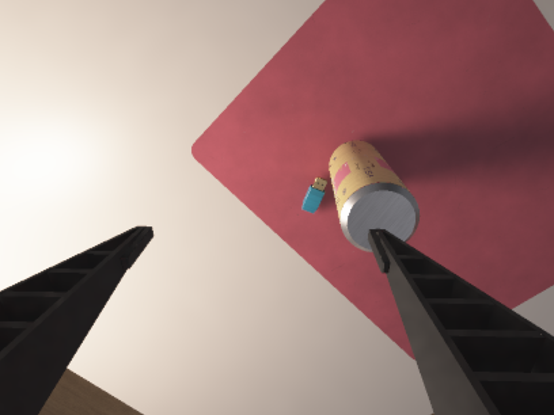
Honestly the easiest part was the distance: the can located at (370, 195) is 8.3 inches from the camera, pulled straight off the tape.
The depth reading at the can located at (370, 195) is 8.3 inches.
